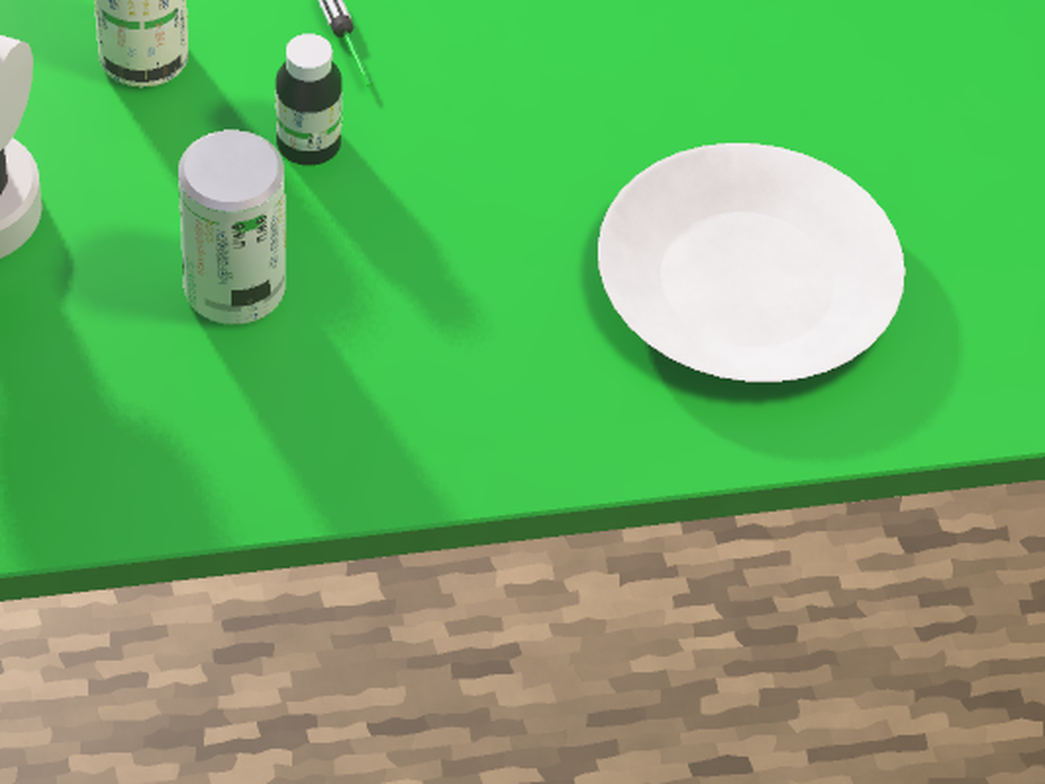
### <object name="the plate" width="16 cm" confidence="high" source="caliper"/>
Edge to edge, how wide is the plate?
16 cm

